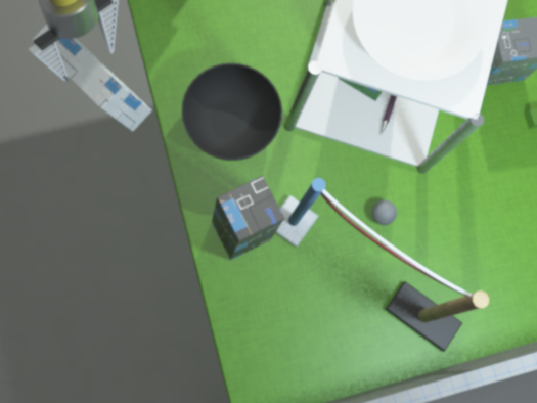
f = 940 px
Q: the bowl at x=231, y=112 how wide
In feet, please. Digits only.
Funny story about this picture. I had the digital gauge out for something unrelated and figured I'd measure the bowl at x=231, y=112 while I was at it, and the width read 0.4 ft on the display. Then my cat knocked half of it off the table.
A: 0.4
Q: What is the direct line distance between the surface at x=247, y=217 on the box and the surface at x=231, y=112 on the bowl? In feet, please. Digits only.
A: 0.7
